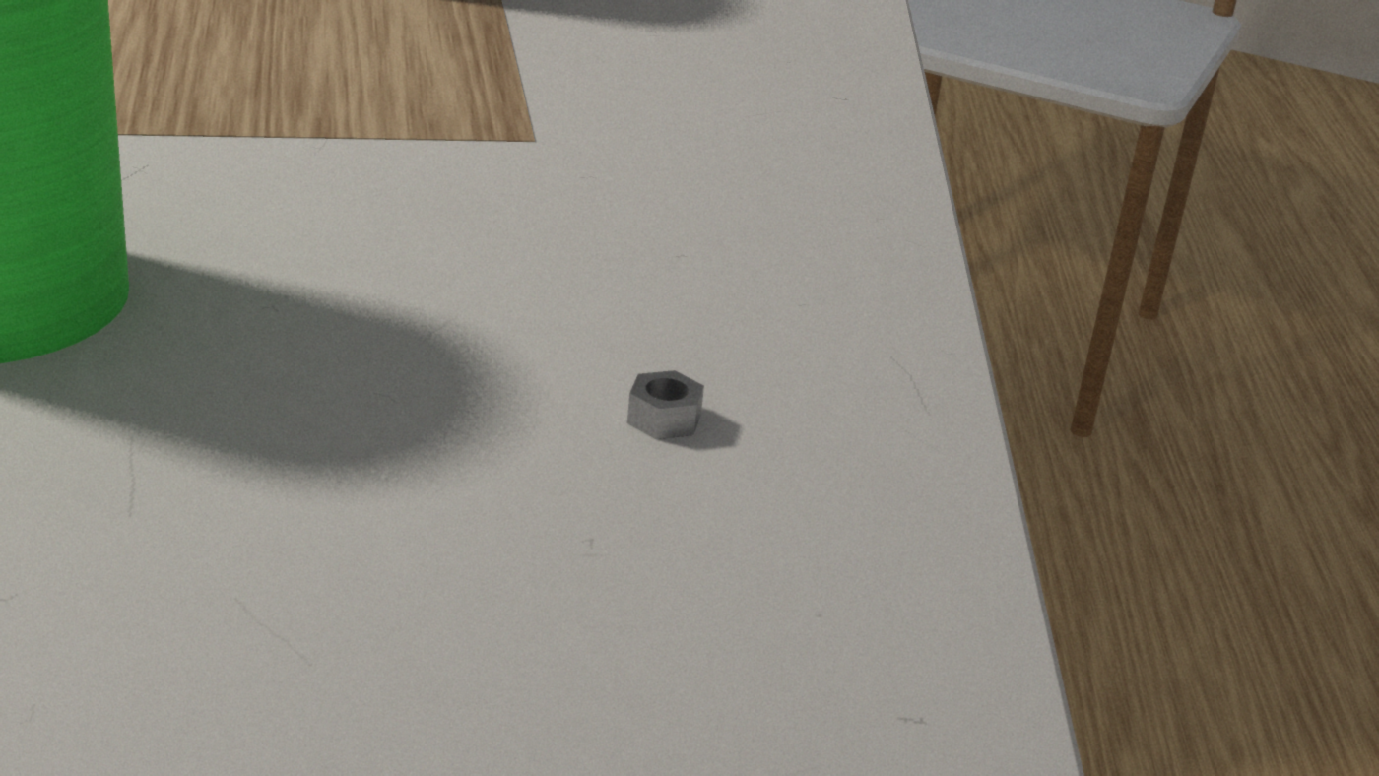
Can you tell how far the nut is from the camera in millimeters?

The camera is 511 mm from the nut.

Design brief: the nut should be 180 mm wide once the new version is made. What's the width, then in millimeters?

About 20 mm.

